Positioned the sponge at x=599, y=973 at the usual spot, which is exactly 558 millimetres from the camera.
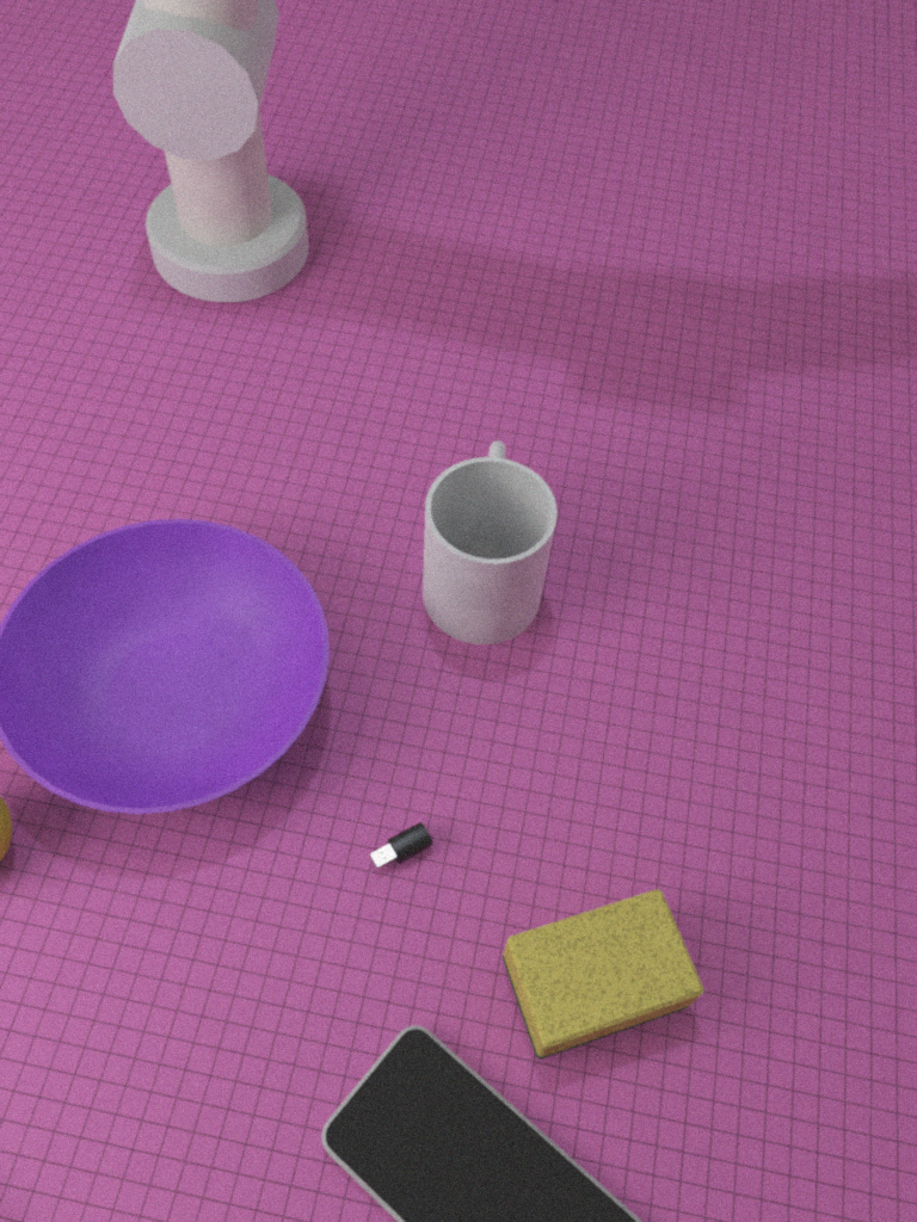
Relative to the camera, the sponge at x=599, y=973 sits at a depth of 558 millimetres.
